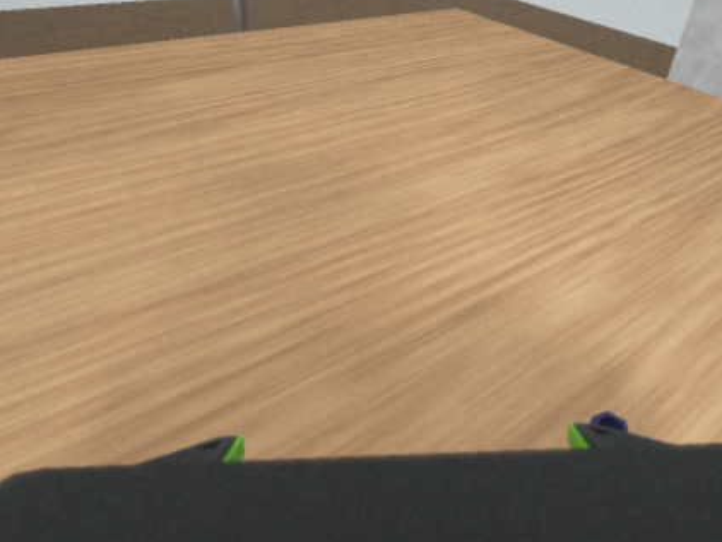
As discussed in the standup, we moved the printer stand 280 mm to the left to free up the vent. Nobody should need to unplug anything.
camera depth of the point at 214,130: 310 mm.
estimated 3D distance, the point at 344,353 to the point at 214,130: 182 mm.
